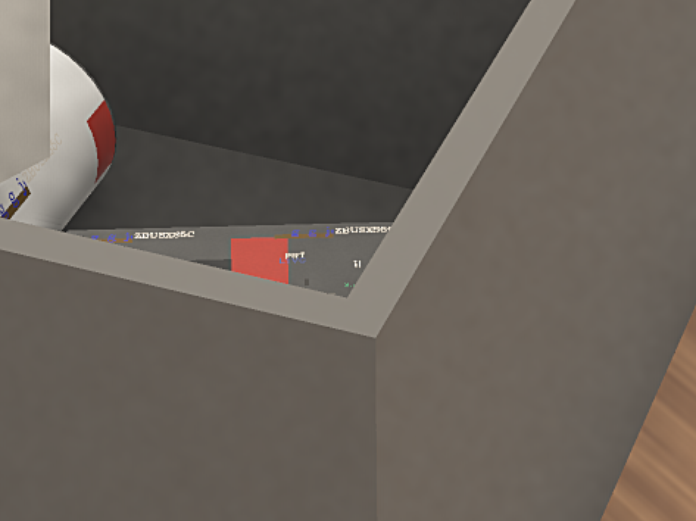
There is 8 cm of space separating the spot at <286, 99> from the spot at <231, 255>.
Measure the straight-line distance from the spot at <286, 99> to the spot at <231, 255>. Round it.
8 cm.
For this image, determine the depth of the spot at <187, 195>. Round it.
71 cm.
